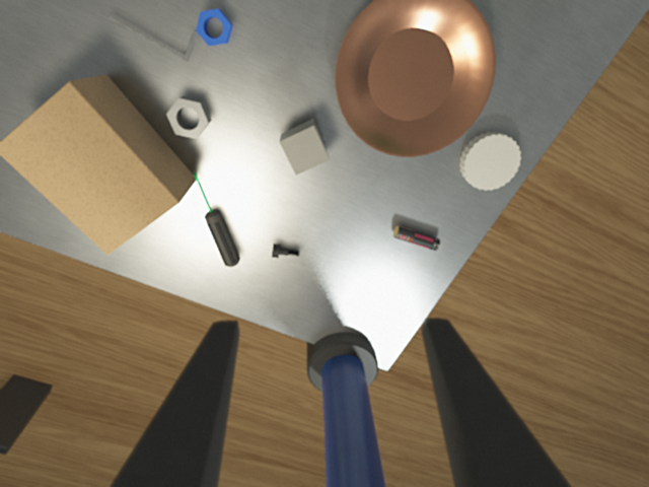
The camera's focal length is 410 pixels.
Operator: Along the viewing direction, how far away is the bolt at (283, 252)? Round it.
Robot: 17in.
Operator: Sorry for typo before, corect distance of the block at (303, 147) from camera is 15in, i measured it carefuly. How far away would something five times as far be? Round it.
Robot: 75in.
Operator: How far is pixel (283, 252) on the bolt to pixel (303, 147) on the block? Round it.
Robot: 5in.
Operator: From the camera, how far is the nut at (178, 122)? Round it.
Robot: 15in.
